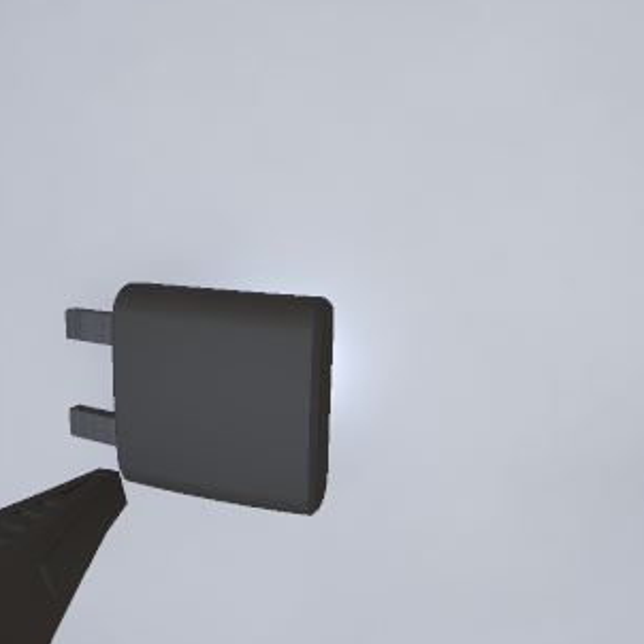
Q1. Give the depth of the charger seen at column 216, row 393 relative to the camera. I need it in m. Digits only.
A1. 0.093

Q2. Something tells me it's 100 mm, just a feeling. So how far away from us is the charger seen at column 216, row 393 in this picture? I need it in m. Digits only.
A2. 0.093

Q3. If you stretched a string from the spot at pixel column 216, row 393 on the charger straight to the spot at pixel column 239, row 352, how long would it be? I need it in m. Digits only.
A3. 0.009

